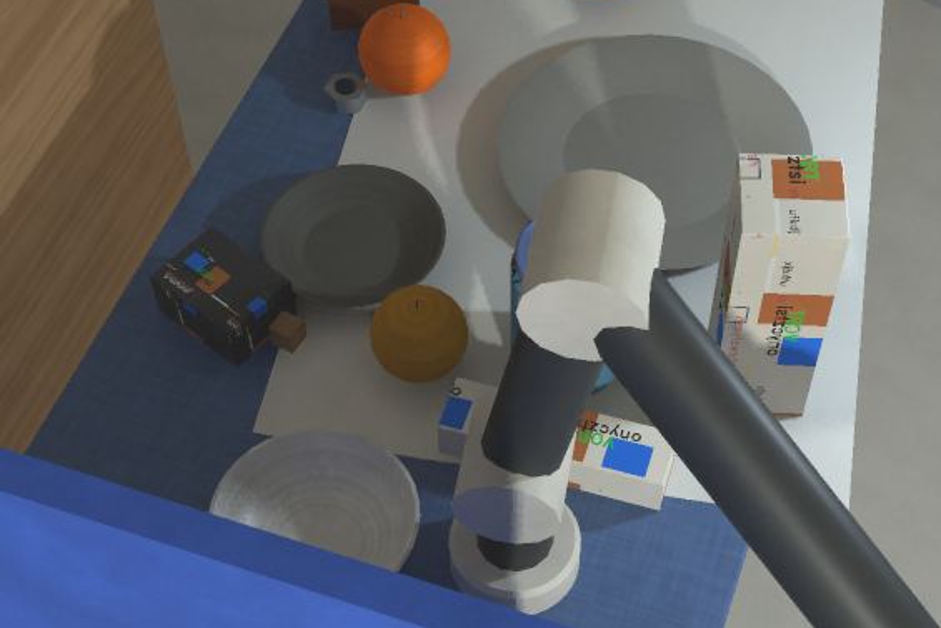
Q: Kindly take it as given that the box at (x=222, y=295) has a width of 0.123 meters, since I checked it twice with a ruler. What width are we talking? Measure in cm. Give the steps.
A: Physical span = 12.3 cm (your figure)
There's nothing to calculate: the width is 12.3 cm.
